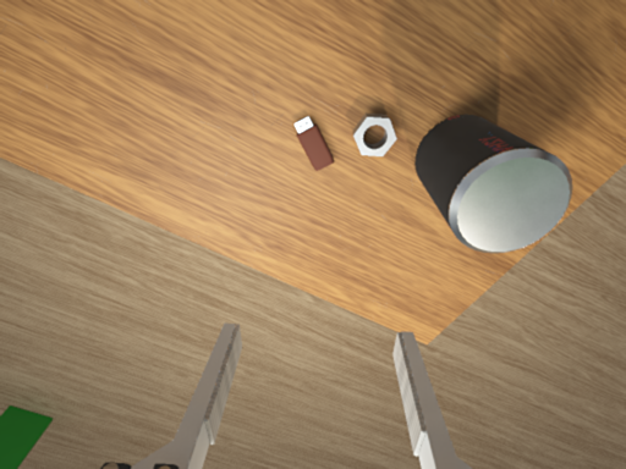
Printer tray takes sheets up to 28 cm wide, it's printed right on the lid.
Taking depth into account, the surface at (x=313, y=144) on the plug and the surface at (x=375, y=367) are 169.8 cm apart.
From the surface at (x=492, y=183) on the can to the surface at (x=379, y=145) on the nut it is 11.3 cm.
